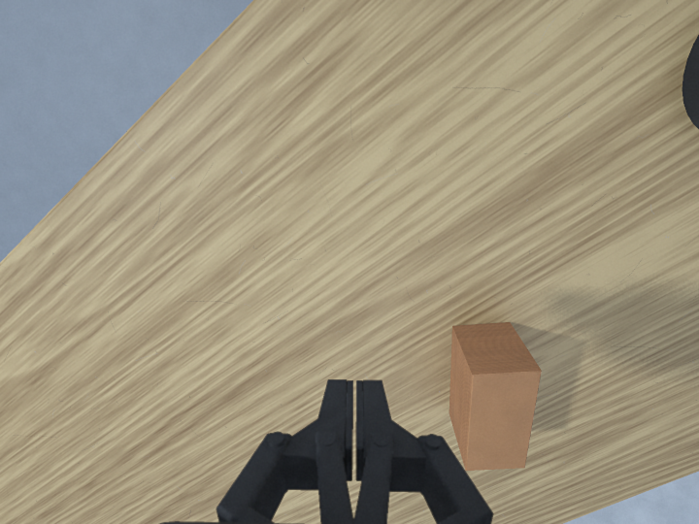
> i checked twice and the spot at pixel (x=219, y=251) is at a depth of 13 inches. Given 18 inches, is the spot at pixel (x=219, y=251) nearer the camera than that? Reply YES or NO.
YES
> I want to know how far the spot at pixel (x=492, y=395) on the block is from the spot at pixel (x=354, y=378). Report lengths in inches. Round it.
5 inches
